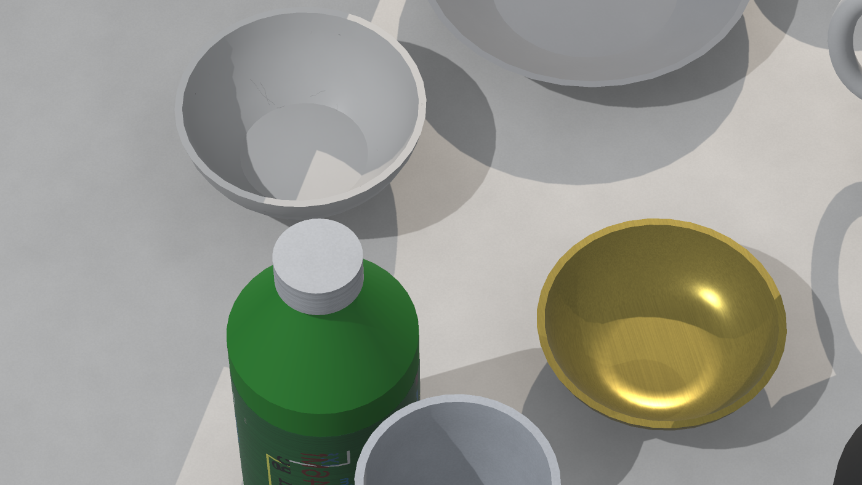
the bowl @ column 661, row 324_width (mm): 94
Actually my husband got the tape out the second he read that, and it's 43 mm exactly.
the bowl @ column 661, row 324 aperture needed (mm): 43
